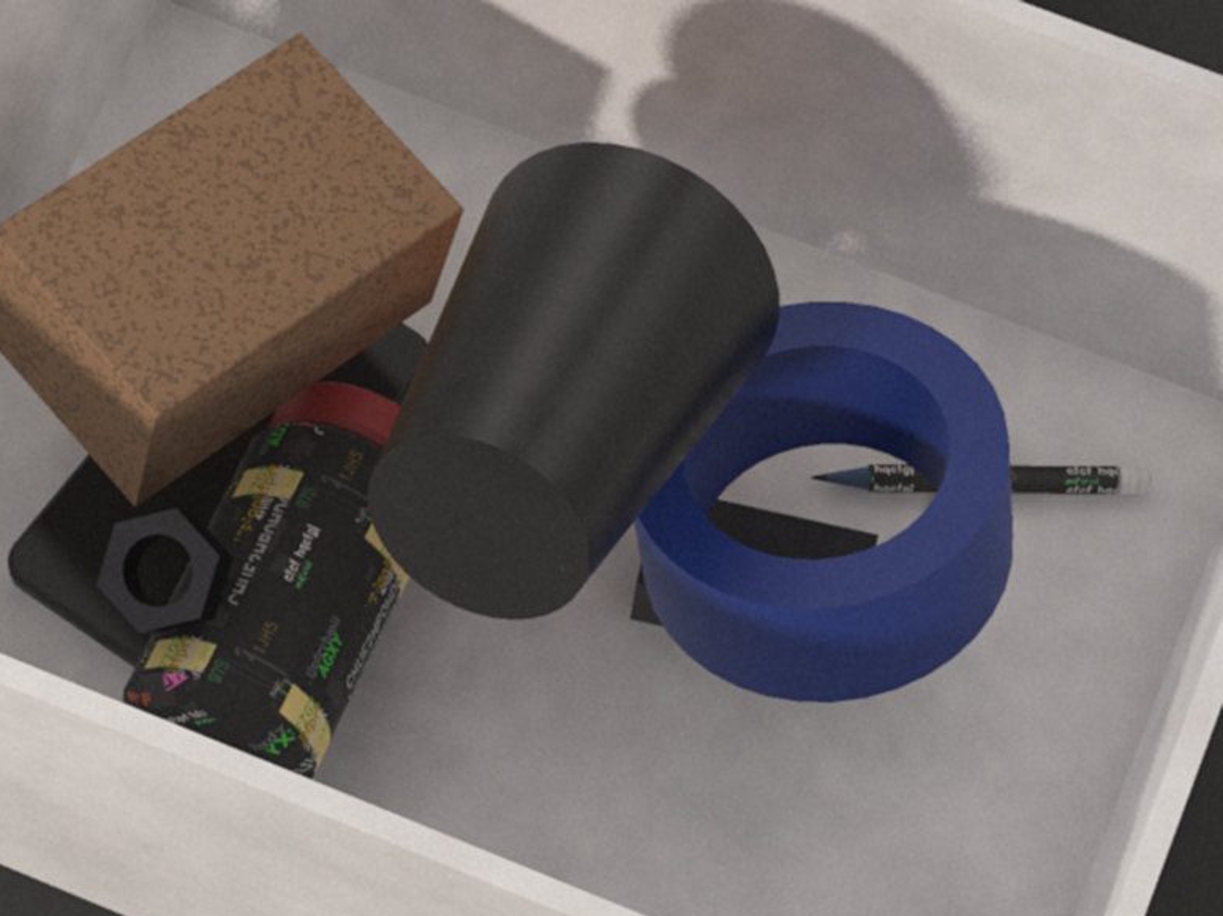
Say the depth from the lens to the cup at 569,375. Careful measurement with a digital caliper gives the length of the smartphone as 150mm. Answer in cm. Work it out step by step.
Physical size ~ 13.5 cm
Edges: (482, 614), (676, 165)
Size in pixels = sqrt((676 - 482)**2 + (614 - 165)**2) = 489 px
Focal length ~ 3790 px
Distance = focal length * physical size / size in pixels = 3790 * 13.5 / 489 = 104.6 cm
